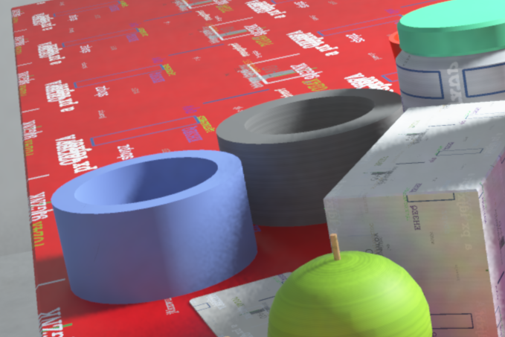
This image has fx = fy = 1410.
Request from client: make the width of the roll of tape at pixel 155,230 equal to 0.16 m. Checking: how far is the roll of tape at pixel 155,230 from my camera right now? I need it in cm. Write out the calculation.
Physical size ≈ 9.7 cm
Edges: (61, 246), (249, 208)
Apparent size = sqrt((249 - 61)^2 + (246 - 208)^2) = 192 px
Distance from the camera = focal length * physical size / apparent size = 1410 * 9.7 / 192 = 71.2 cm
